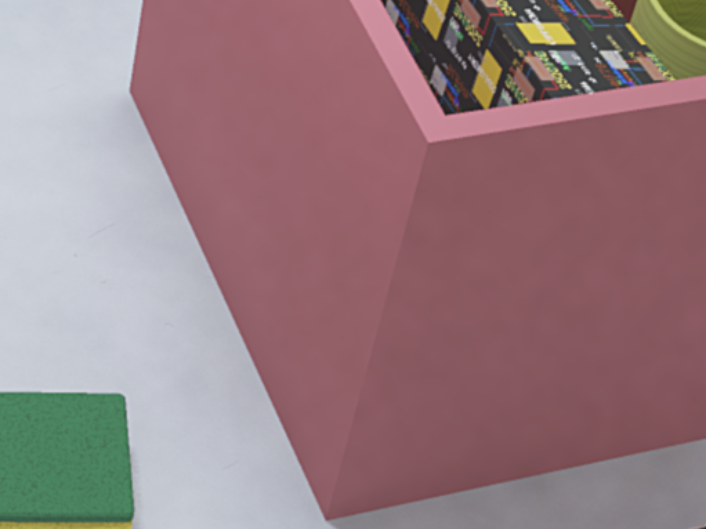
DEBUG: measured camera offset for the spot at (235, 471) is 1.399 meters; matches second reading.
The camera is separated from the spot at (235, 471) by 1.399 meters.
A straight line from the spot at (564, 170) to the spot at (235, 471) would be 0.289 meters long.
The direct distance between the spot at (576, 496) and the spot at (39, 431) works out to 0.31 meters.
